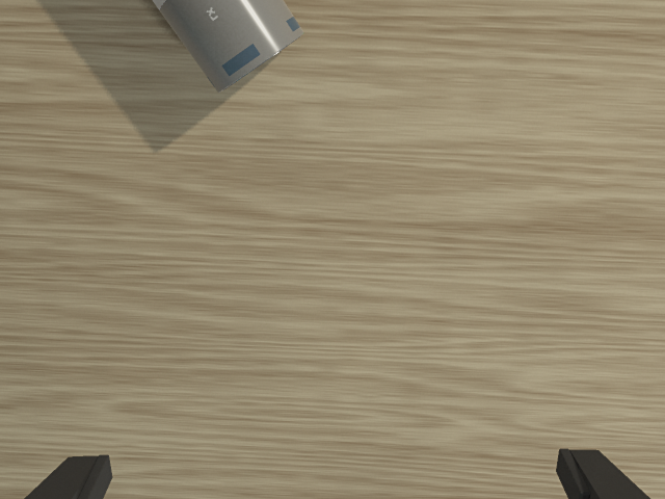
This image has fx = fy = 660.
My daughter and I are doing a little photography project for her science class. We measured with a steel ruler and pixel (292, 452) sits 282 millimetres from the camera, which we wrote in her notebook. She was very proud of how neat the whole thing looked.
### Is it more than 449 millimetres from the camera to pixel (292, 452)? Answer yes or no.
no

